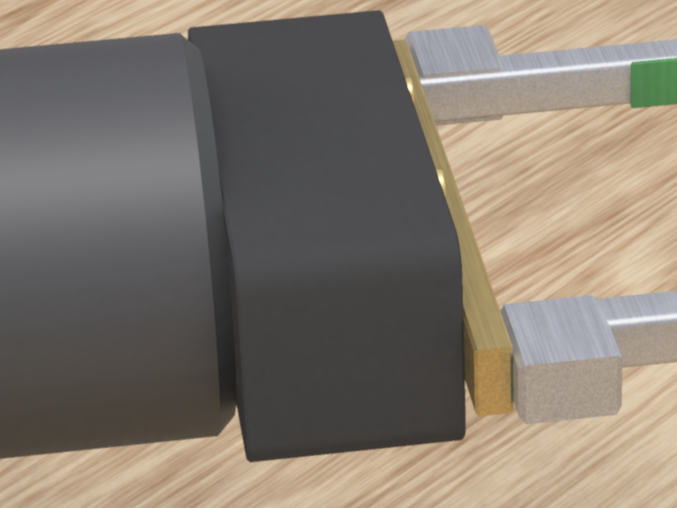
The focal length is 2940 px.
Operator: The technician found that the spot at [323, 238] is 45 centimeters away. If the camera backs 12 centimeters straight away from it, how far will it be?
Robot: 57 centimeters
